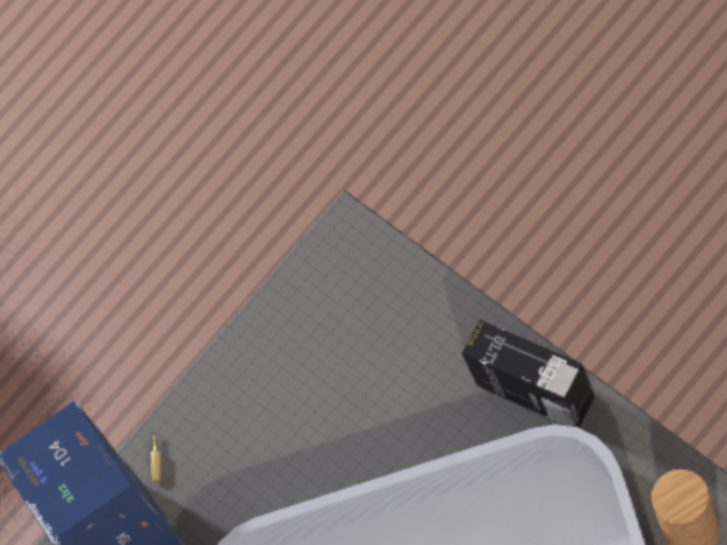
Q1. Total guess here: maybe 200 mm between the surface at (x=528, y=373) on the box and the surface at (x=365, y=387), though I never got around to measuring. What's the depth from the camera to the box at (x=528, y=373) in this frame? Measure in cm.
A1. 235

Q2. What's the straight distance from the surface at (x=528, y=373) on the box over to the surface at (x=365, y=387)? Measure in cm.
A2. 15

